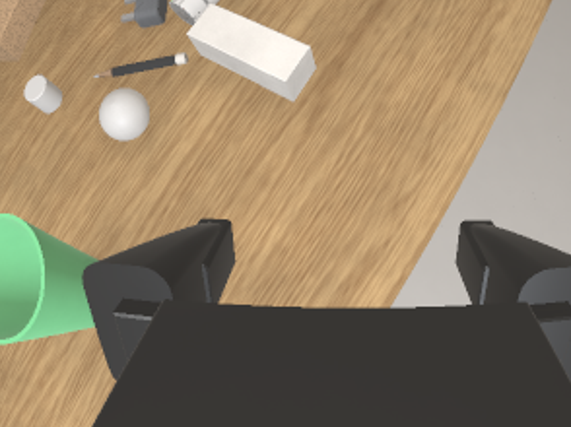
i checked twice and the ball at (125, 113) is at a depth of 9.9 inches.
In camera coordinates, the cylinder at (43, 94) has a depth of 11 inches.
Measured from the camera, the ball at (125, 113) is 9.9 inches away.
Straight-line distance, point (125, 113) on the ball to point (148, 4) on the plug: 3.3 inches.
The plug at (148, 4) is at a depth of 11.1 inches.
